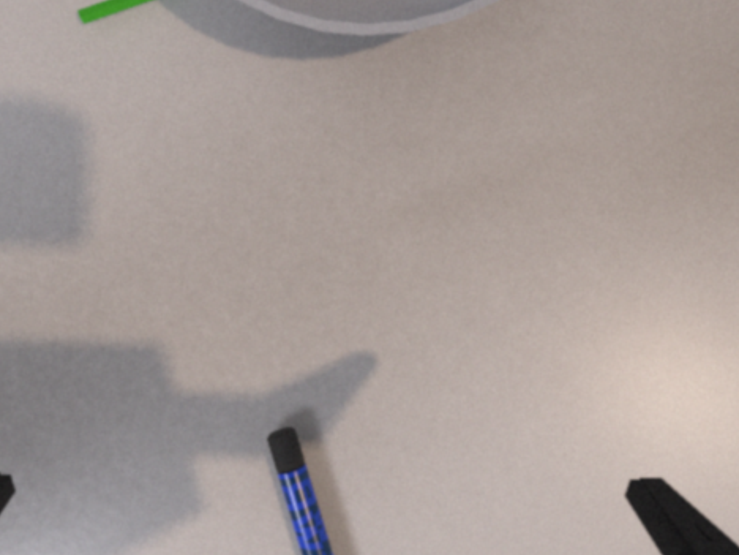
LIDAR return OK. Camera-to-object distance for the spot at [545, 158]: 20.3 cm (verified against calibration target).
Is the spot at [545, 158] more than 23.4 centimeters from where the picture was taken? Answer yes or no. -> No.
